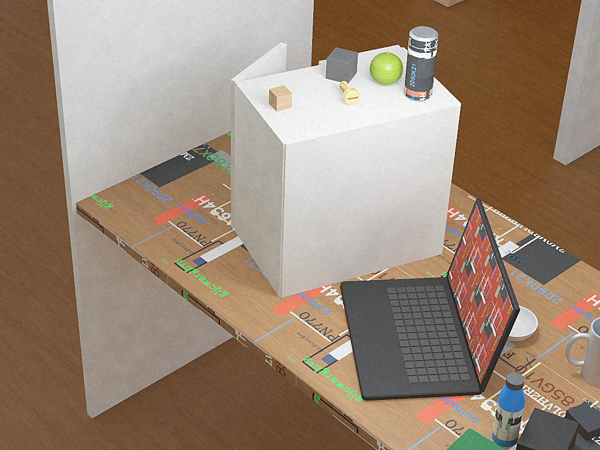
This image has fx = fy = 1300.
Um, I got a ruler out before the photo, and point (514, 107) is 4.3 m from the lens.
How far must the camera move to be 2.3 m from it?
2 m
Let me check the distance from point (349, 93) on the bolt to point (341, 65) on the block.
0.08 m
